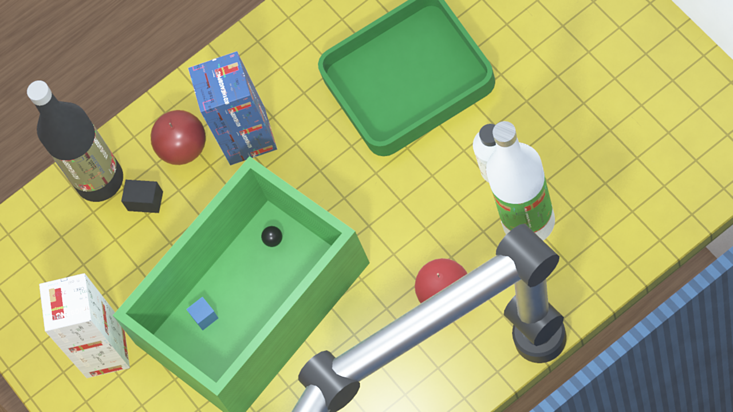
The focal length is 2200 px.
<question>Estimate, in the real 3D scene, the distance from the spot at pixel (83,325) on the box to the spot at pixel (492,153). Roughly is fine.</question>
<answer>2 feet</answer>
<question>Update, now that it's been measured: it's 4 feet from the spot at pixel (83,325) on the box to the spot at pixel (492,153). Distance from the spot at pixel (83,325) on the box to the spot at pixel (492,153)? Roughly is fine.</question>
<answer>4 feet</answer>
